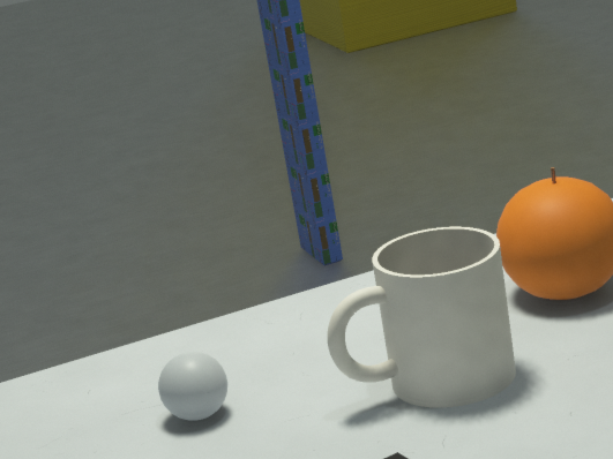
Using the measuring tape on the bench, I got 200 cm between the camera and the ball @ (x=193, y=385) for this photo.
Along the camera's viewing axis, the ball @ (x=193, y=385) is 200 cm out.
